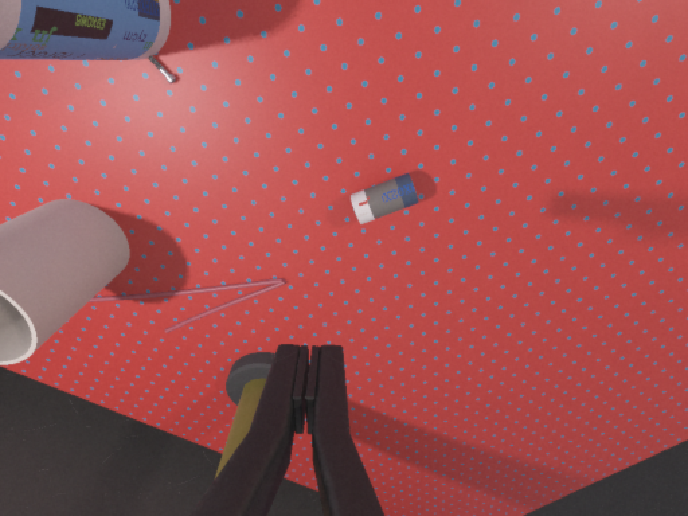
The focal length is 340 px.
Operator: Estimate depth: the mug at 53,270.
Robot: Roughly 238 mm from the viewpoint.
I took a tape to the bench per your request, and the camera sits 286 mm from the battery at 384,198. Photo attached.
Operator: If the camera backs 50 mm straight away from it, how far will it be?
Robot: Going by the figure you gave, it's 336 mm.
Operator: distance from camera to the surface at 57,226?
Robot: That's 280 mm.
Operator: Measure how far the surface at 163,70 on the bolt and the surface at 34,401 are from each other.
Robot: Straight line: 532 mm.
